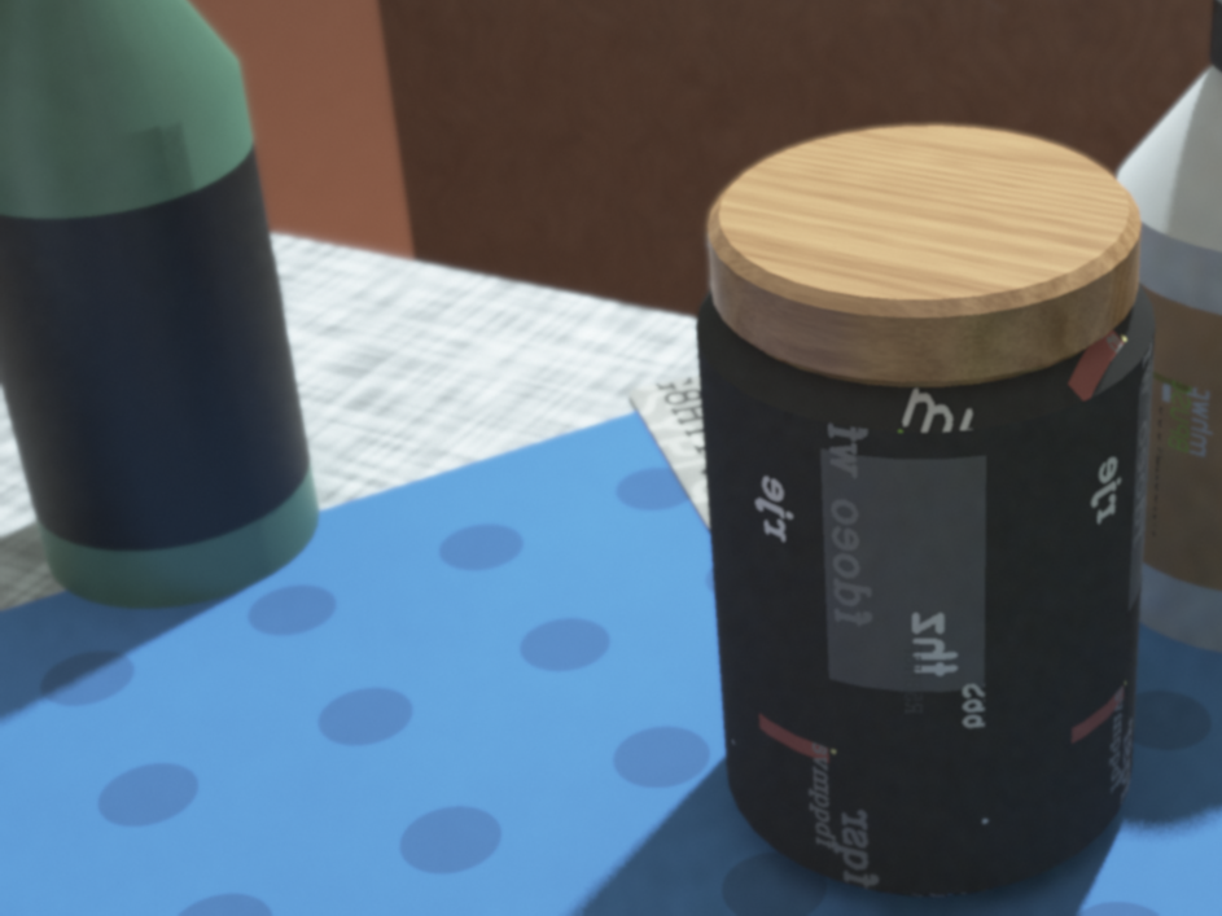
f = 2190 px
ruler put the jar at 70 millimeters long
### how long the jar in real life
70 millimeters

